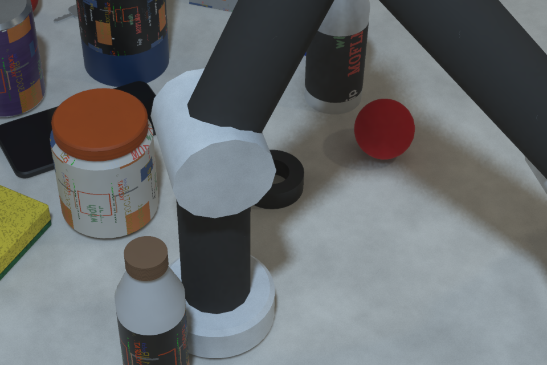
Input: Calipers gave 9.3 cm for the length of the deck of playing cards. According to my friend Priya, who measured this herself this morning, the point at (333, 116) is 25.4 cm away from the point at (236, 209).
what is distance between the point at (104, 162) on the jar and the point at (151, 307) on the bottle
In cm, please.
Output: 13.3cm
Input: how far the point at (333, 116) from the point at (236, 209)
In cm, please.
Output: 25.4cm
